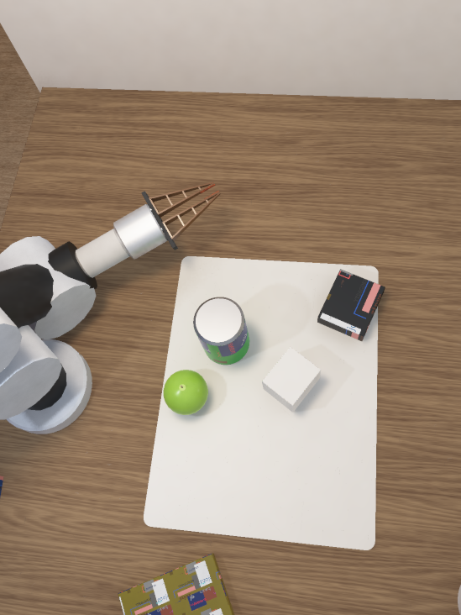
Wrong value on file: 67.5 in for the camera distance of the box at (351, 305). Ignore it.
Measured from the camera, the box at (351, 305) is 37.8 in away.
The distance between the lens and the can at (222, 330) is 34.6 in.
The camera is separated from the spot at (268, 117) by 44.7 in.
